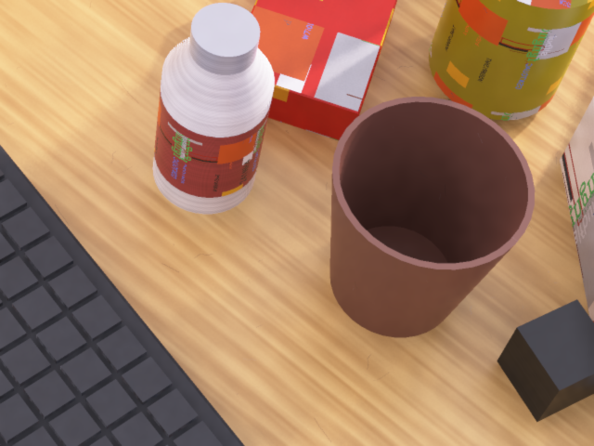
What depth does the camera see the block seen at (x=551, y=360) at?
62.6cm
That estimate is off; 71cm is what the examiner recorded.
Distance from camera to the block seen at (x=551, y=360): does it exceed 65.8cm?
Yes
